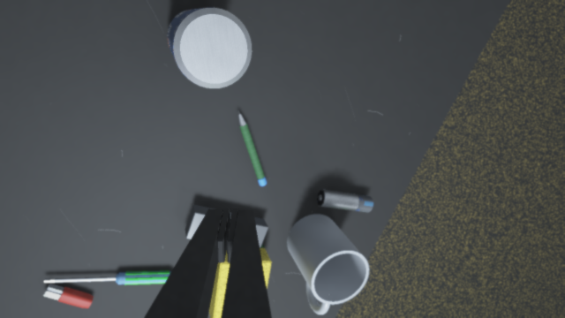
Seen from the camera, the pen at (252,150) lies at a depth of 0.427 meters.
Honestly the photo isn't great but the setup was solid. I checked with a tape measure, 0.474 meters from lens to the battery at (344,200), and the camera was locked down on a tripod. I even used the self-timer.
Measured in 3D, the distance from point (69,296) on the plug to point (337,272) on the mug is 0.304 meters.
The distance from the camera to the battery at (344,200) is 0.474 meters.
